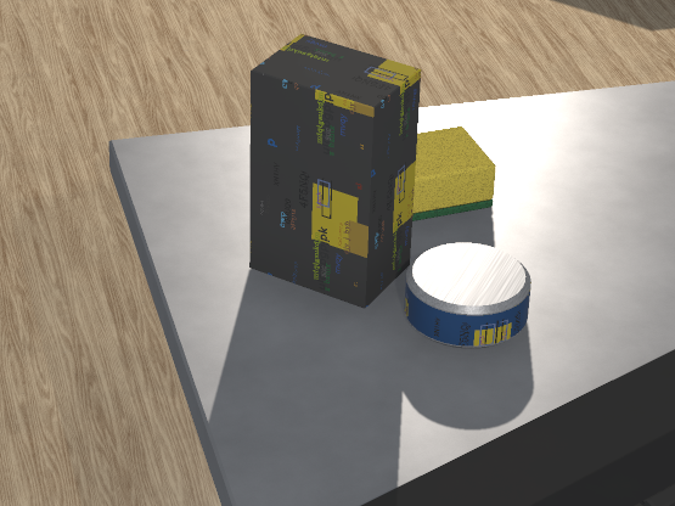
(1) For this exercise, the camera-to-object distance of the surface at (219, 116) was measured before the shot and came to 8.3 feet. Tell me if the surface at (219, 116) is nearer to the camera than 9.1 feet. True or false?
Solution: True.
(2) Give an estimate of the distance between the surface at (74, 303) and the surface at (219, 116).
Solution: I get 1.5 feet.
